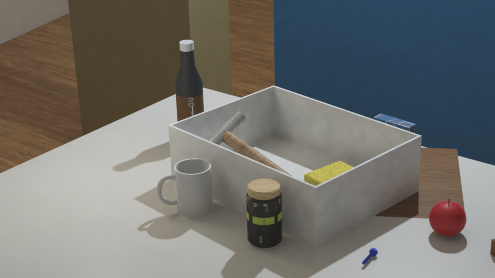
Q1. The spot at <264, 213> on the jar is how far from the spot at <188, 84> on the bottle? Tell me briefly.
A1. Approximately 1.6 feet.

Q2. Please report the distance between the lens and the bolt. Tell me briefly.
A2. 5.3 feet from the camera.

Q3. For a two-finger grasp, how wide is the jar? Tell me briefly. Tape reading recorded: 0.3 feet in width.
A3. 0.3 feet wide.

